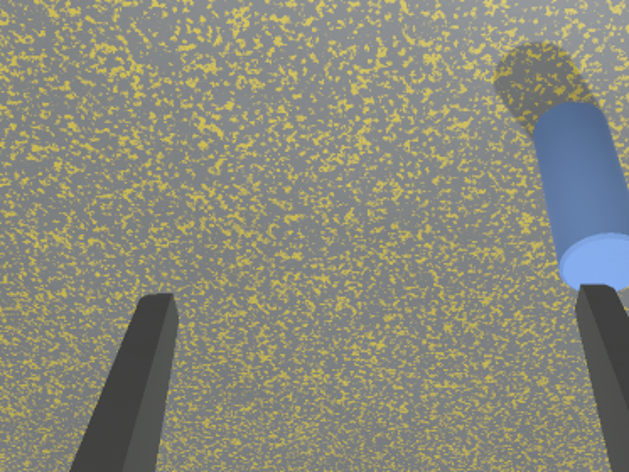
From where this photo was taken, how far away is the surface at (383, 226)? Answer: 25 cm
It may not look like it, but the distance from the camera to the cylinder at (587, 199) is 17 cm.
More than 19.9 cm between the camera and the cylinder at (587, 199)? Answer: nope
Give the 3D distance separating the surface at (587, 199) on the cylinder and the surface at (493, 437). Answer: 15.8 cm
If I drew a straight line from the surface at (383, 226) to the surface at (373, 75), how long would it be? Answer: 5.1 cm
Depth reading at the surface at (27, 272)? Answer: 25.7 cm
